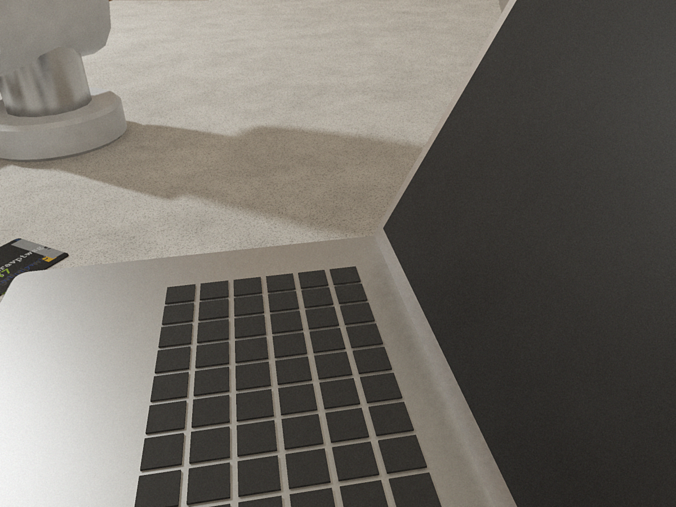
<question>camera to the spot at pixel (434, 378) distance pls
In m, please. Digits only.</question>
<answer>0.274</answer>
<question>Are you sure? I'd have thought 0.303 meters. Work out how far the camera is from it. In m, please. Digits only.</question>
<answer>0.274</answer>
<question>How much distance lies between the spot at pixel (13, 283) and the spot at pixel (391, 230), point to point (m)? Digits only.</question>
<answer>0.229</answer>
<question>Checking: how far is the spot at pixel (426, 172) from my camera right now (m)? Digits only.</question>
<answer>0.353</answer>
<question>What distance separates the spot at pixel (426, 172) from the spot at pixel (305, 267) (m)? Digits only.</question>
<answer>0.092</answer>
